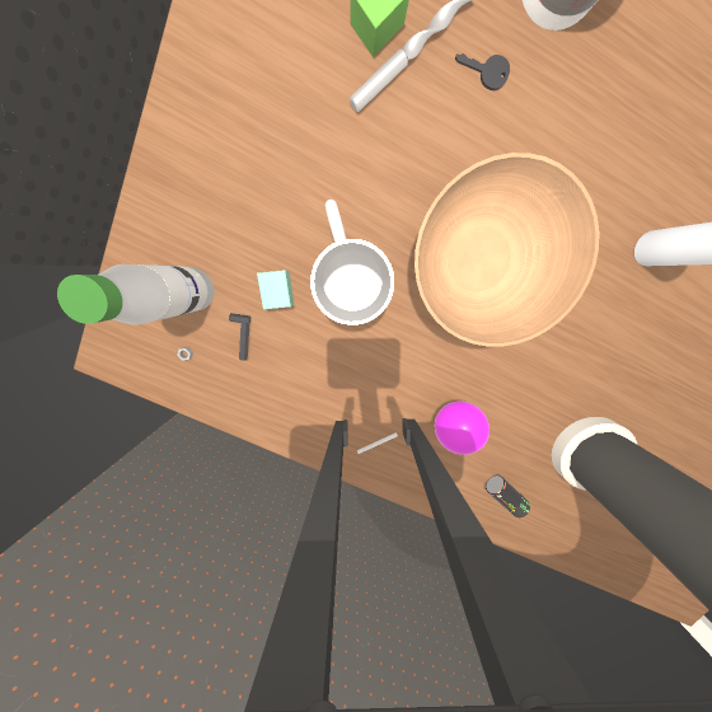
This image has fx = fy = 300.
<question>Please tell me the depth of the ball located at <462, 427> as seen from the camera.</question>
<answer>30.2 centimeters, roughly.</answer>
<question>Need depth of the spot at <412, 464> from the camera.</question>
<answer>37.3 centimeters from the camera.</answer>
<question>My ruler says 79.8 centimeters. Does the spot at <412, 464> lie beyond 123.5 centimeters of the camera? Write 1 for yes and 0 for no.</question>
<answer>0</answer>
